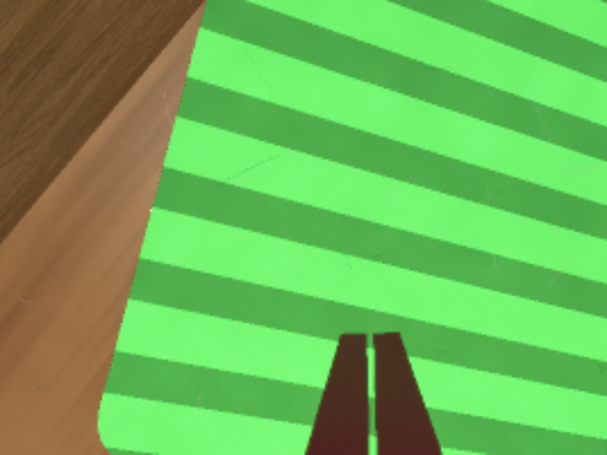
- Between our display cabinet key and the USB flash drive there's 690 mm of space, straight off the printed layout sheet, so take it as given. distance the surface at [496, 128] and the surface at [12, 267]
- 130 mm
